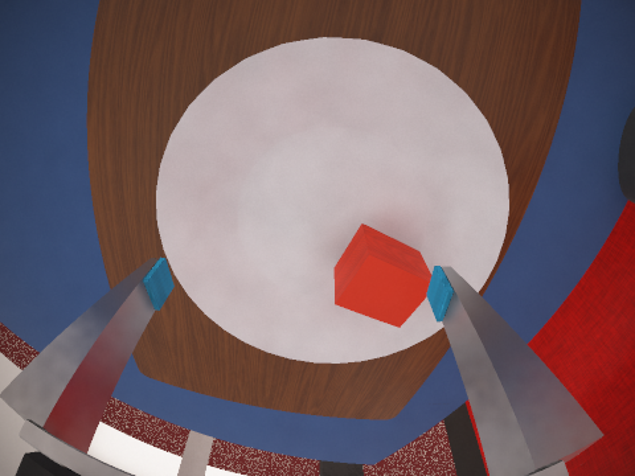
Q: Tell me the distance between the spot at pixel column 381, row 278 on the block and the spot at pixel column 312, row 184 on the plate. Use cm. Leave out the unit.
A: 6
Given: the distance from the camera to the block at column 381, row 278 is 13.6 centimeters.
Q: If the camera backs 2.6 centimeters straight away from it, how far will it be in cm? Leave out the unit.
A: 16.2
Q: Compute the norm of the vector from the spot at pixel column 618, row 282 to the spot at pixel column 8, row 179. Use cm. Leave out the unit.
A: 82.3
